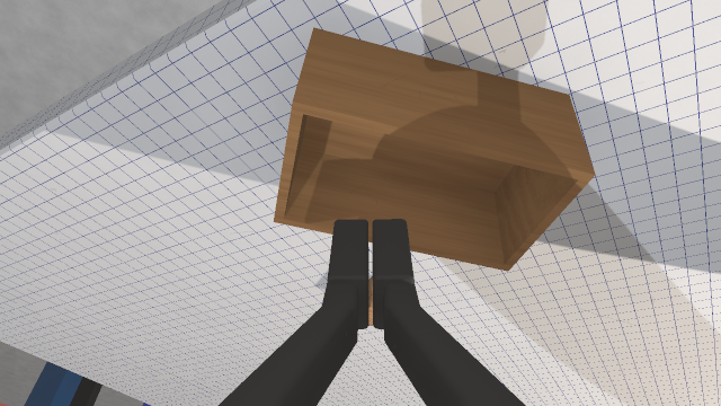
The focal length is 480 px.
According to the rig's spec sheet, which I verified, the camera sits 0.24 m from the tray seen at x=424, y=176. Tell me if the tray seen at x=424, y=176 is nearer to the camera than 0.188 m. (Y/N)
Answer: N
